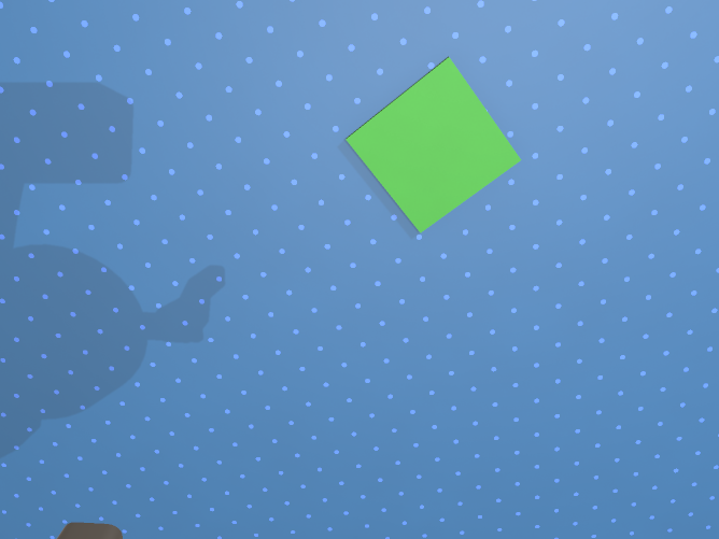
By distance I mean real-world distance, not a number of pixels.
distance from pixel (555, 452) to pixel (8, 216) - 30.6cm
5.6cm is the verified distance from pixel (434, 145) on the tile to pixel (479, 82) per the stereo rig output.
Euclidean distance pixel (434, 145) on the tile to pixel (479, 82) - 5.6cm
